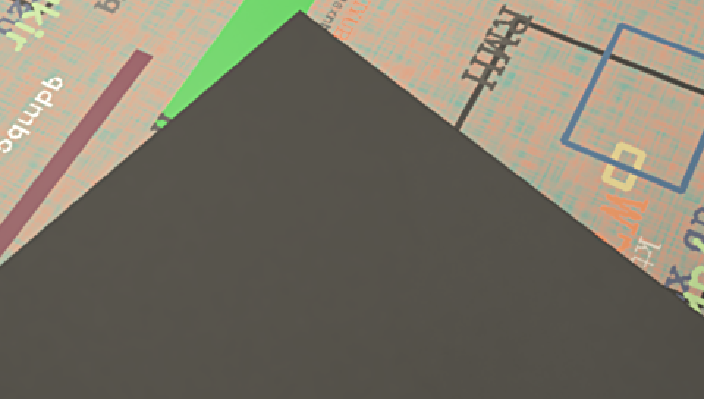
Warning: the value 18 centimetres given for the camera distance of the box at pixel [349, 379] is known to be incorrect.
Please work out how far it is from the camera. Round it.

15 centimetres

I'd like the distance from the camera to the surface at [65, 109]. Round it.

28 centimetres

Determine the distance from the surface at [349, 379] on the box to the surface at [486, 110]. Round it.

14 centimetres

